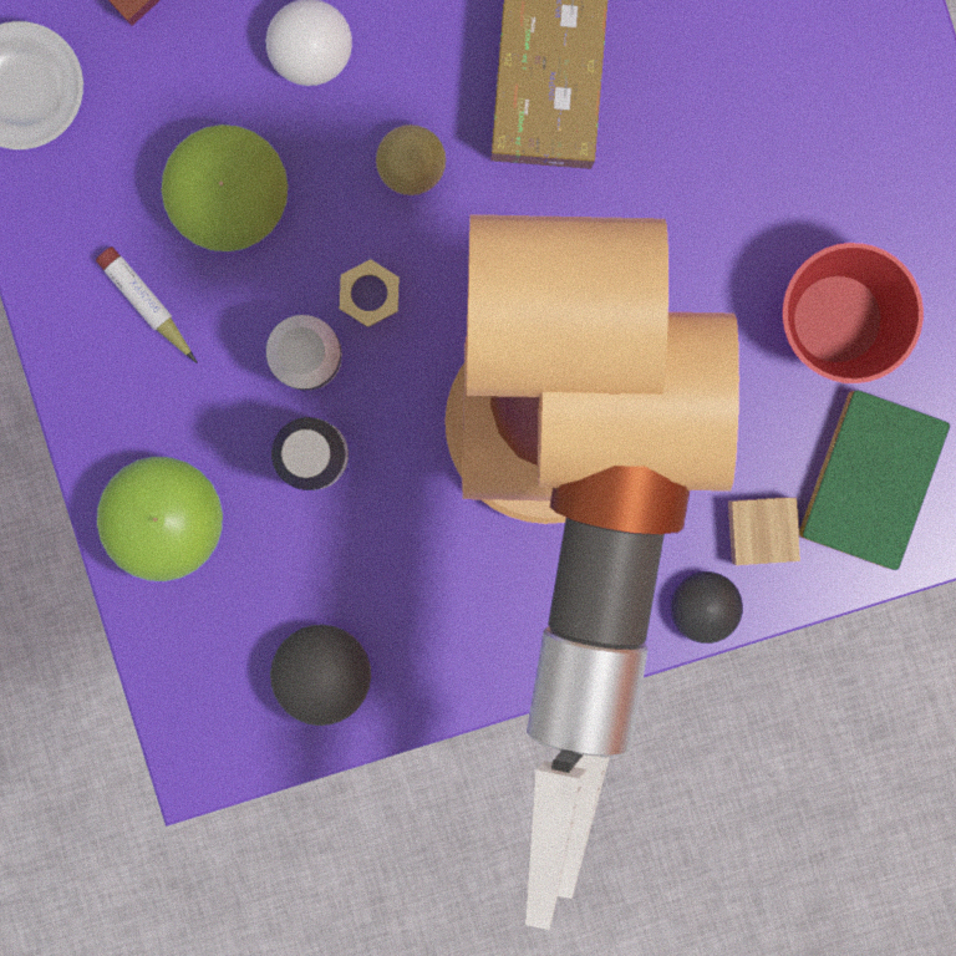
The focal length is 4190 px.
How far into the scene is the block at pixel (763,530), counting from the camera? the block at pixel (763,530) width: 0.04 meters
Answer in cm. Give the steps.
Actual span = 4.0 cm (as stated)
Opposite edges: (731, 533), (797, 529)
Span in the image = √((797 - 731)² + (533 - 529)²) = 66 px
Distance = focal length × actual span / span in the image = 4190 × 4.0 / 66 = 253.9 cm
